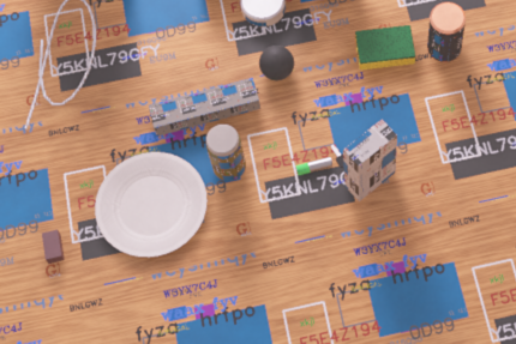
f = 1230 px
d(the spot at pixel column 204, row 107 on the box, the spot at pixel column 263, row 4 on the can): 24 centimetres
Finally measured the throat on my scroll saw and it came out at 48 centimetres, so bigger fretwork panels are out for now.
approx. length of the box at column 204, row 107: 19 centimetres
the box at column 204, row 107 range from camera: 226 centimetres
